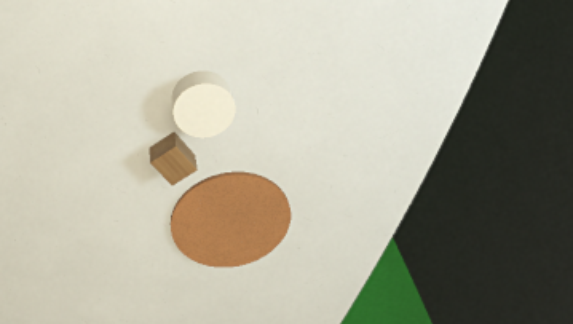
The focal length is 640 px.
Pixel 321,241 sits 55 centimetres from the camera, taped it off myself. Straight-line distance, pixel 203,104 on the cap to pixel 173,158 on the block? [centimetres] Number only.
4.8
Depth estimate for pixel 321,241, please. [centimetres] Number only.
55
